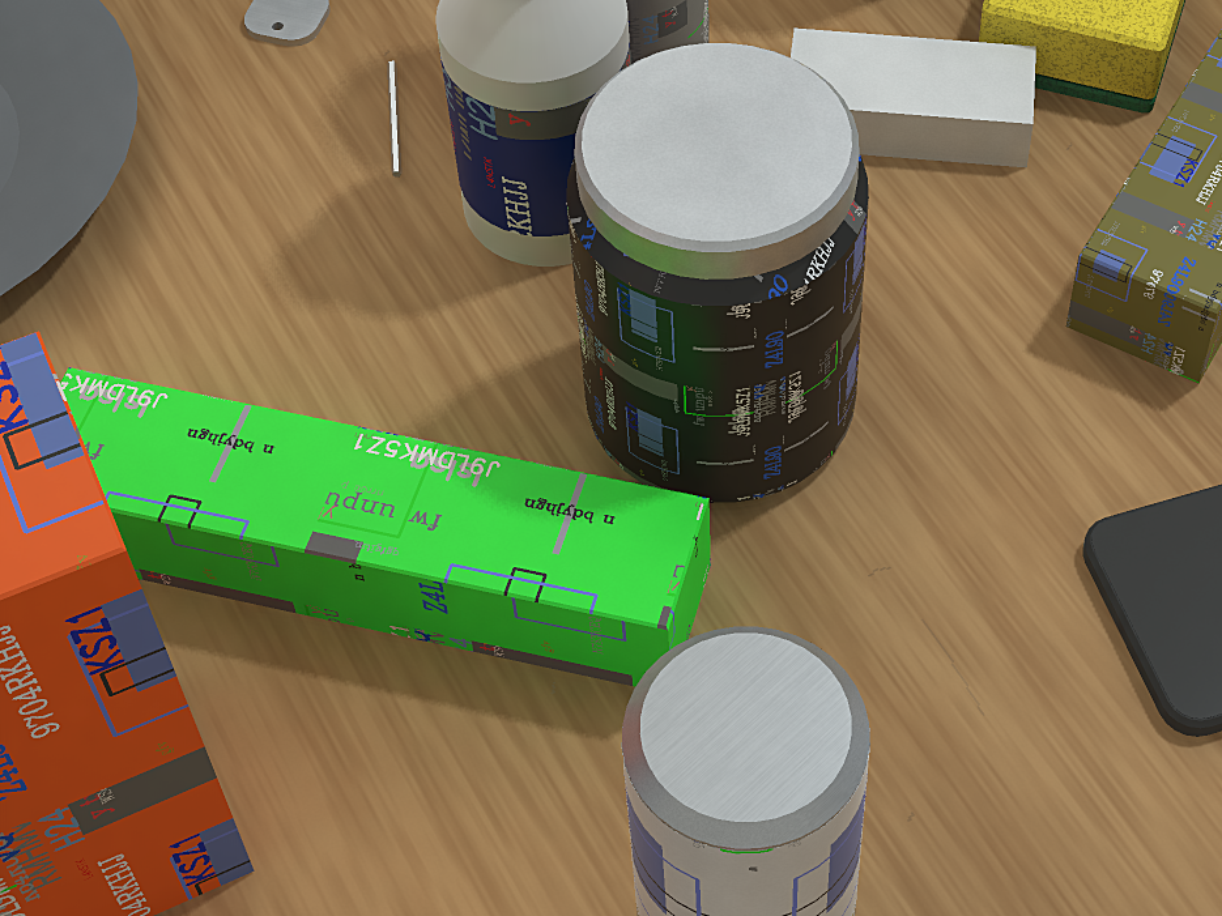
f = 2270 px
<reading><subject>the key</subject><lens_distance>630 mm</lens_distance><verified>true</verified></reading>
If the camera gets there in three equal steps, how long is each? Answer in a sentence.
That would be 210 mm.
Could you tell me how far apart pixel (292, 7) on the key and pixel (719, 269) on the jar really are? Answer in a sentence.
The direct distance between pixel (292, 7) on the key and pixel (719, 269) on the jar works out to 221 mm.
